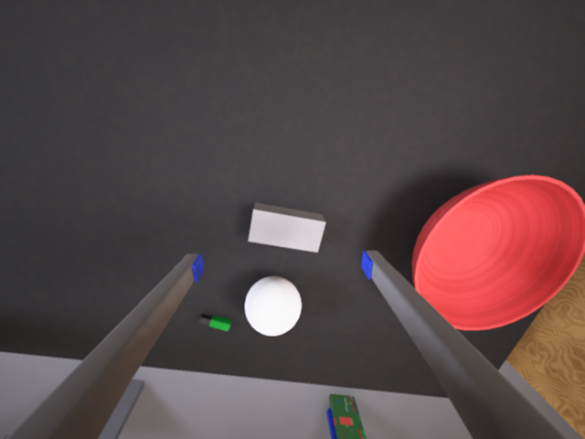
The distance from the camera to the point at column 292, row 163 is 9.1 inches.
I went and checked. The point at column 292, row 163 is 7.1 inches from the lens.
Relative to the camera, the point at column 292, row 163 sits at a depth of 7.1 inches.
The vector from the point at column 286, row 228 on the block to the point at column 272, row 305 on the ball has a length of 2.2 inches.
